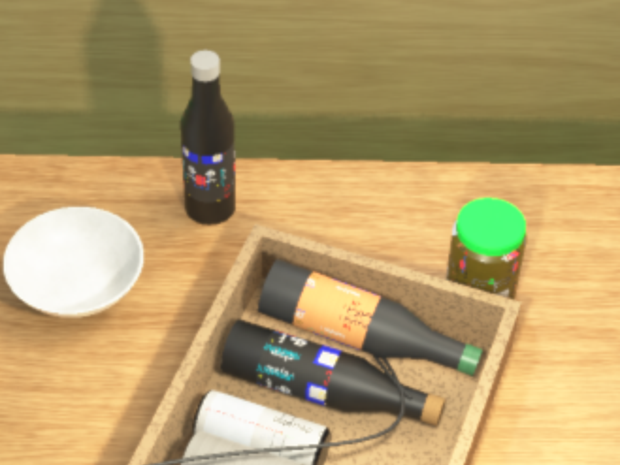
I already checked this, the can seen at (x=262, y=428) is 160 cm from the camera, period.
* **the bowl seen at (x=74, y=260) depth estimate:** 181 cm
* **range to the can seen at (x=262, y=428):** 160 cm
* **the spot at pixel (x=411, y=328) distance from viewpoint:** 164 cm
